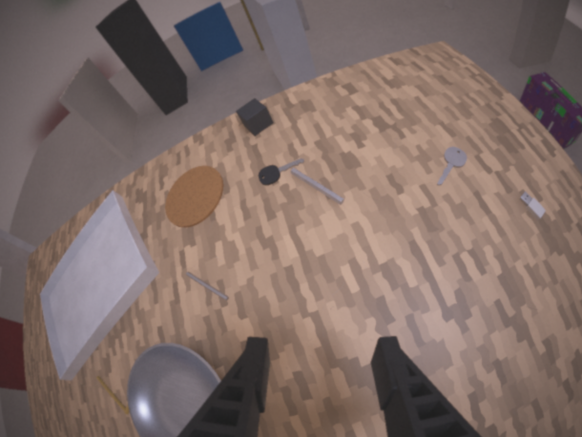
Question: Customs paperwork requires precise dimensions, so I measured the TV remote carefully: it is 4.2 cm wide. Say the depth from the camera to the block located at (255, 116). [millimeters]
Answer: Around 331 mm.

